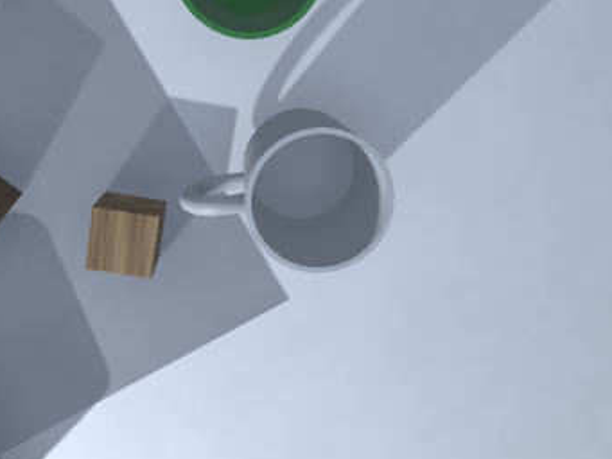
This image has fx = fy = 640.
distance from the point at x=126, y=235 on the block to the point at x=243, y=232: 8.1 centimetres.
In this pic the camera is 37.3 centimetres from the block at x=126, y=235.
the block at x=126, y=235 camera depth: 37.3 centimetres.
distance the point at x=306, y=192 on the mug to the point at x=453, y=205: 10 centimetres.
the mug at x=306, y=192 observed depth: 41.4 centimetres.
